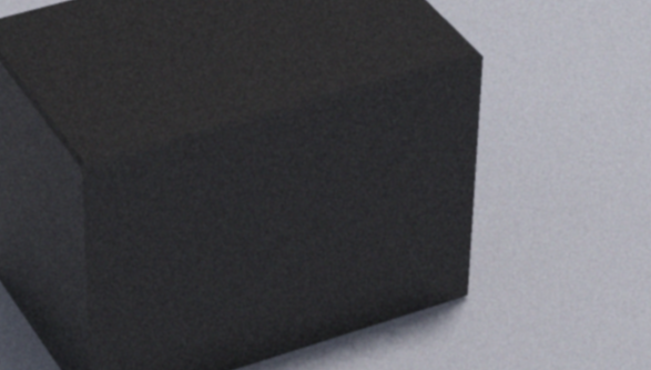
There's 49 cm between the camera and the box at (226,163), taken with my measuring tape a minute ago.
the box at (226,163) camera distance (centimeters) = 49
